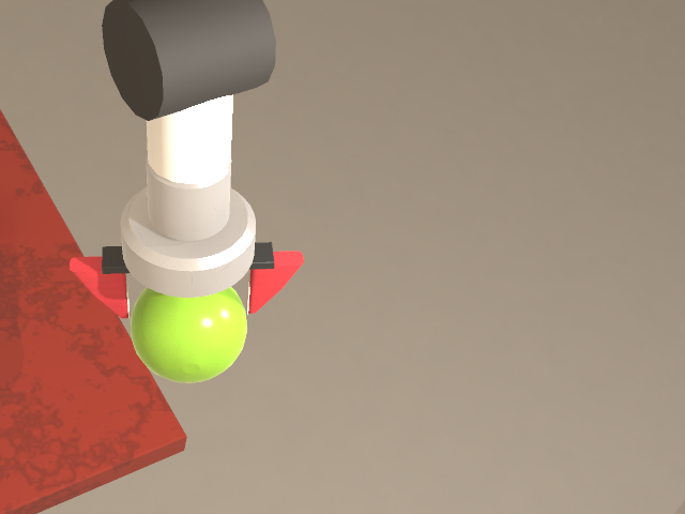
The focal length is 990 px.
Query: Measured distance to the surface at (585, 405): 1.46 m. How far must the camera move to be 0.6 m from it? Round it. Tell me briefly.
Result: That would be 0.86 m.
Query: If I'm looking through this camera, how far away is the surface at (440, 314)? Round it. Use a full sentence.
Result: Along the camera's viewing axis, the surface at (440, 314) is 1.51 m out.
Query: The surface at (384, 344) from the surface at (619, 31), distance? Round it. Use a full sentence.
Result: In the real scene, the surface at (384, 344) and the surface at (619, 31) are separated by 1.06 m, point to point.
